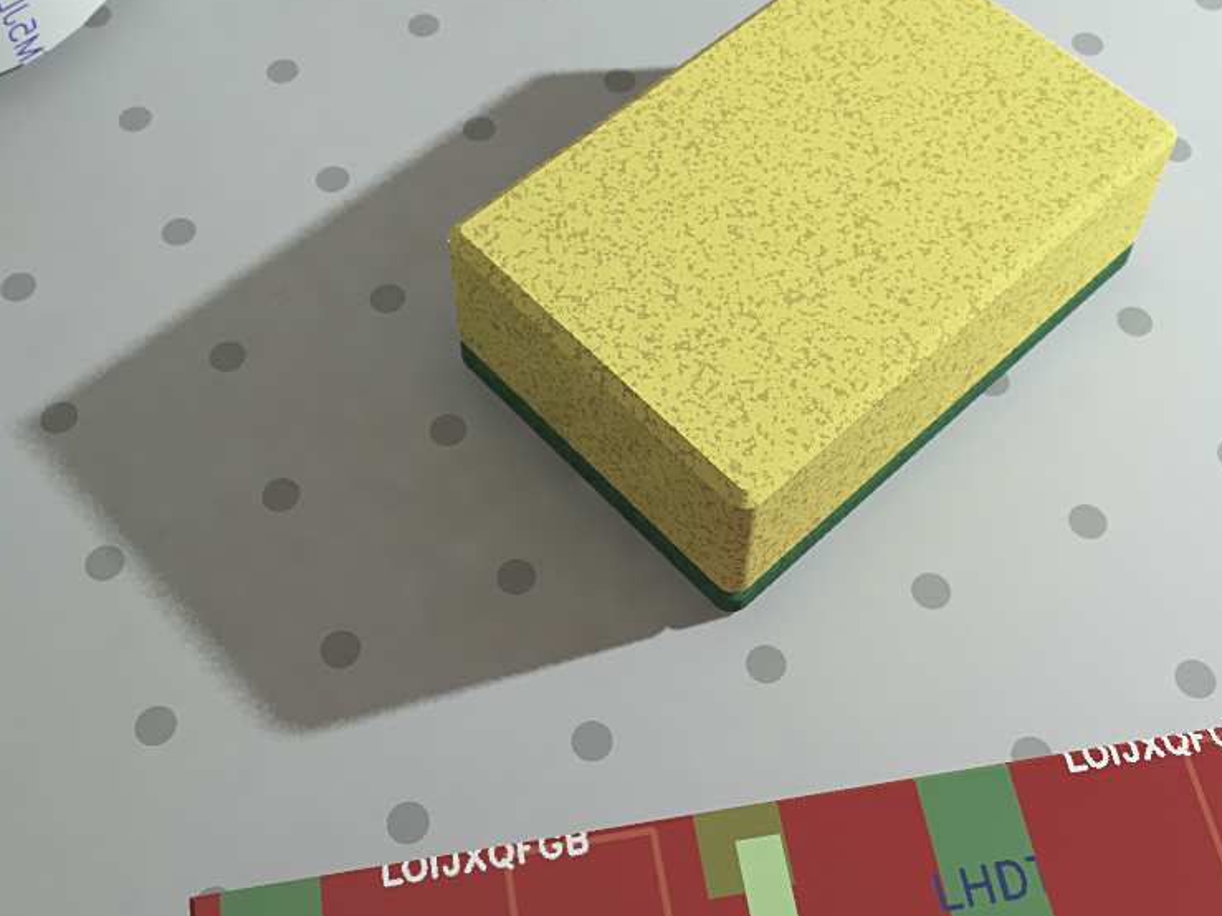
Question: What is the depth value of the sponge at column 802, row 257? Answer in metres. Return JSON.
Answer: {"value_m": 0.274}

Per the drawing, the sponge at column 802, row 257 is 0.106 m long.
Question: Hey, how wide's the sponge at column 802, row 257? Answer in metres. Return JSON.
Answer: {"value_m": 0.072}

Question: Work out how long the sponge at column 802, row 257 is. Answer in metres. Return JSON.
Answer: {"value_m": 0.106}

